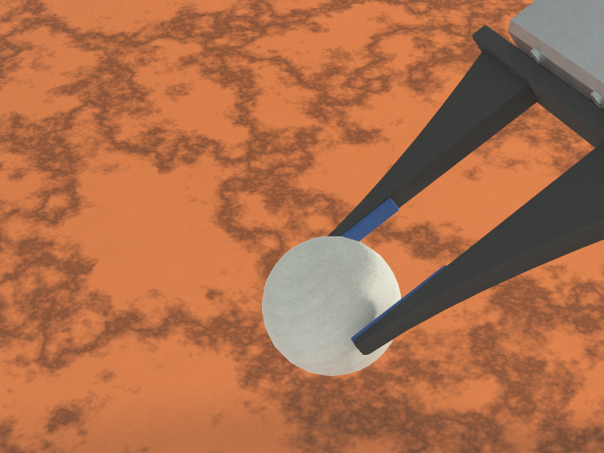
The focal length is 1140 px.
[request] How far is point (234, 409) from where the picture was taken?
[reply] Approximately 66.9 centimeters.
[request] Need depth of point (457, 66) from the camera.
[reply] Approximately 95.5 centimeters.
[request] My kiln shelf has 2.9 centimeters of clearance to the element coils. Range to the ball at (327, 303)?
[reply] Approximately 30.6 centimeters.
